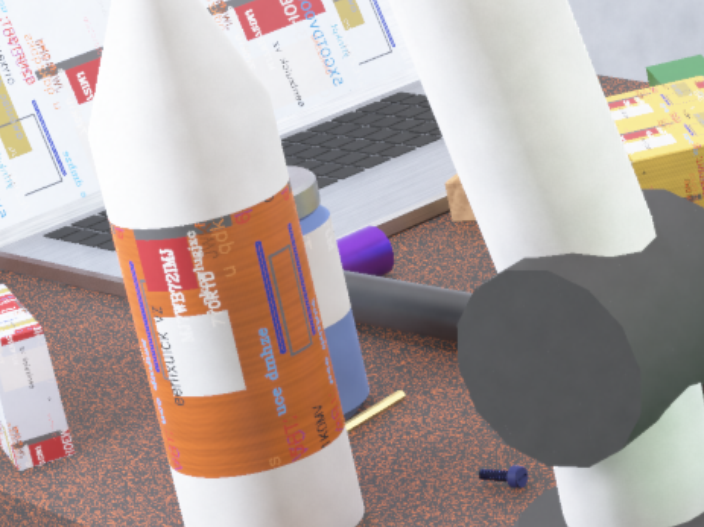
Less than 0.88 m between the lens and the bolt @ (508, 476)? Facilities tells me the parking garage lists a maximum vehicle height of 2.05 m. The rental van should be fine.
No
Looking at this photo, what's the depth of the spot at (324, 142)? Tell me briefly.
Seen from the camera, the spot at (324, 142) lies at a depth of 1.95 m.
